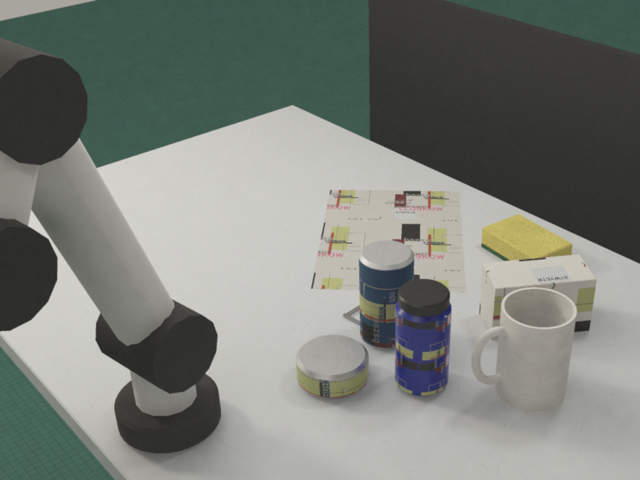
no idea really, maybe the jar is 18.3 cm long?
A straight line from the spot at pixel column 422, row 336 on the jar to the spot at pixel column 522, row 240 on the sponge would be 34.5 cm long.
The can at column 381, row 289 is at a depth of 106.9 cm.
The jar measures 6 cm across.
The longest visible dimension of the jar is 13.5 cm.
